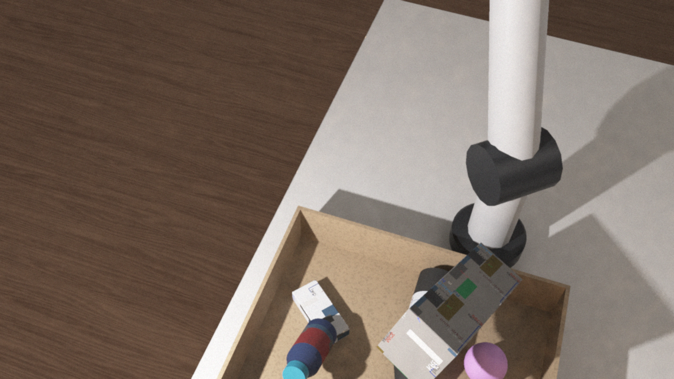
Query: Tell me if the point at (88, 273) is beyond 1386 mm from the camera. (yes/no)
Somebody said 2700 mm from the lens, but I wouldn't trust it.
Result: yes
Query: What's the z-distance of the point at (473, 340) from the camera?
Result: roughly 963 mm
